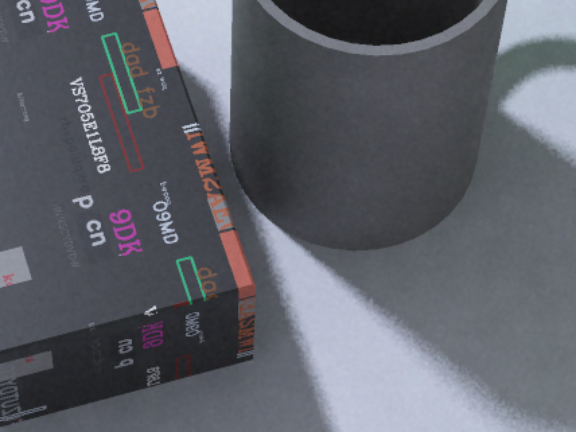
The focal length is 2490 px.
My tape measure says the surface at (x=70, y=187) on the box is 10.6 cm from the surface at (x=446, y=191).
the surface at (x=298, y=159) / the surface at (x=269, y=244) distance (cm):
4.2
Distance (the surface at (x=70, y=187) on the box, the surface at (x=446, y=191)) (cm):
10.6
